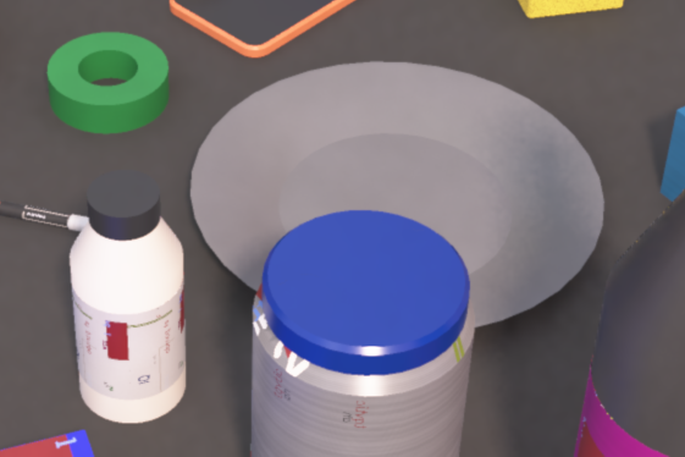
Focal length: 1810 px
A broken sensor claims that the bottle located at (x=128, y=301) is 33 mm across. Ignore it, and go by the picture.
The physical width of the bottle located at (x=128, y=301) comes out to 46 mm.
